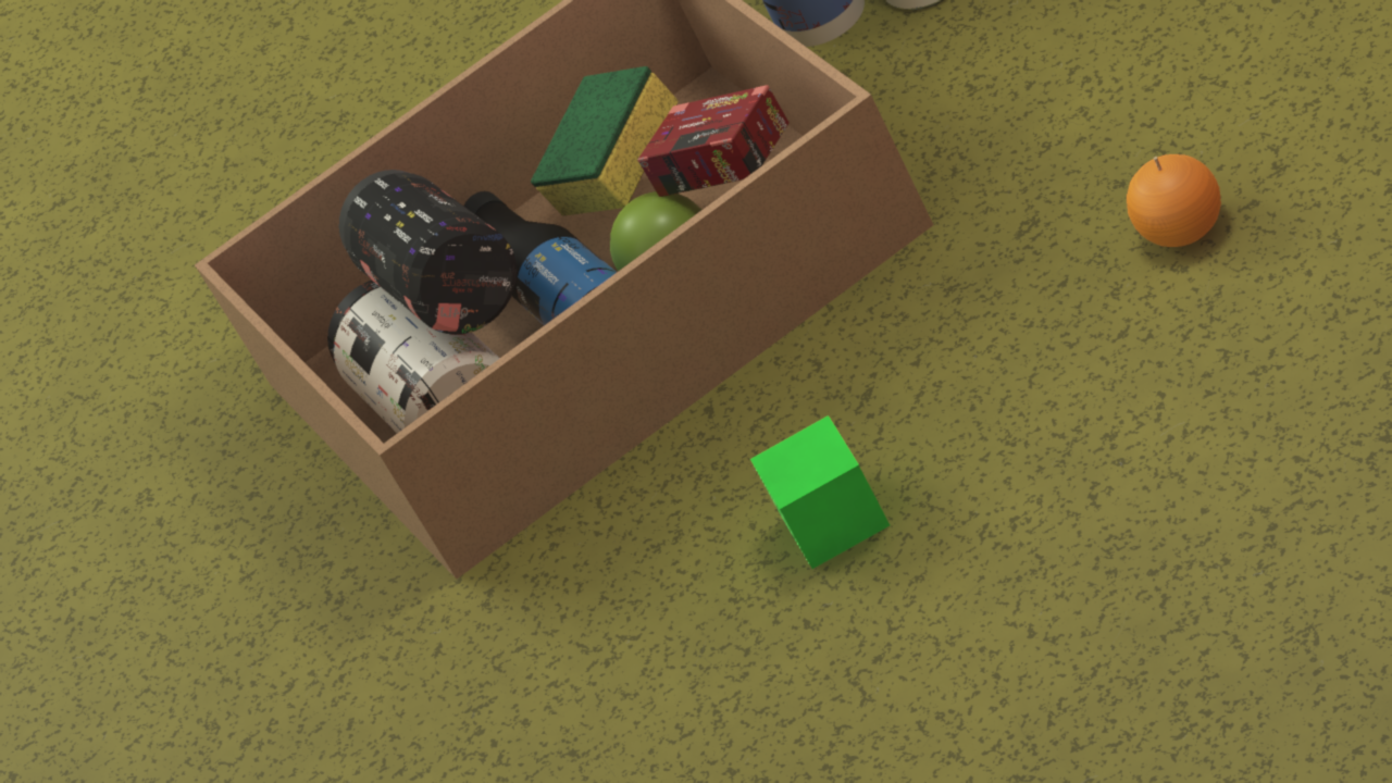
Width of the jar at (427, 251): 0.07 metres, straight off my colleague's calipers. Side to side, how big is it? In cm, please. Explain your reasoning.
Physical size ≈ 7.0 cm (as stated)
There's nothing to calculate: the width is 7.0 cm.
